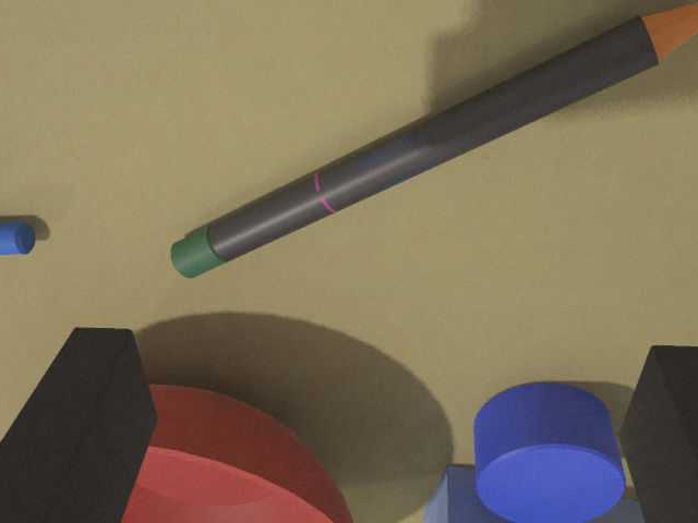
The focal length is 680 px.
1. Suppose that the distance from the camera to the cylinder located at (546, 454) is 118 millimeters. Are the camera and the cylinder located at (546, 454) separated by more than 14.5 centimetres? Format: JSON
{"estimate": false}
